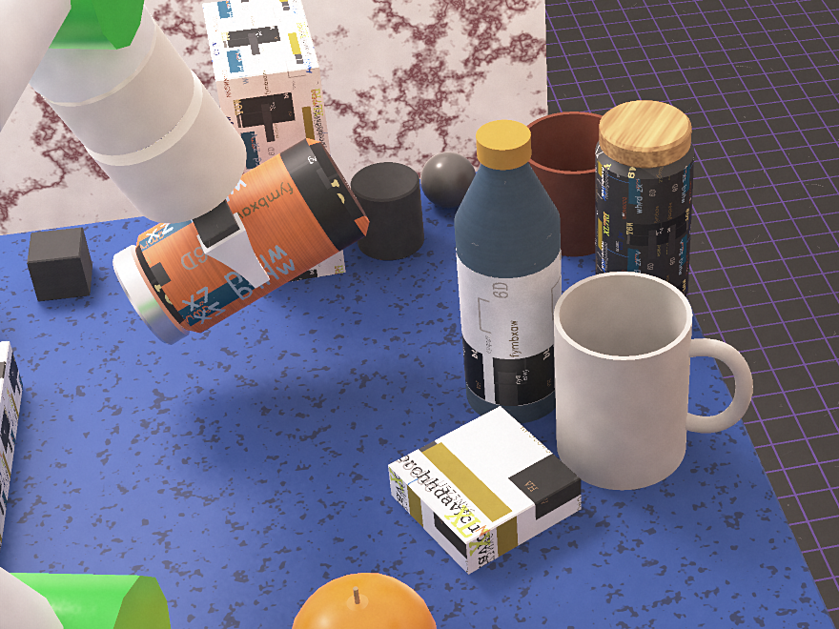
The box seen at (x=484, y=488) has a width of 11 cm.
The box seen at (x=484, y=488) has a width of 11 cm.
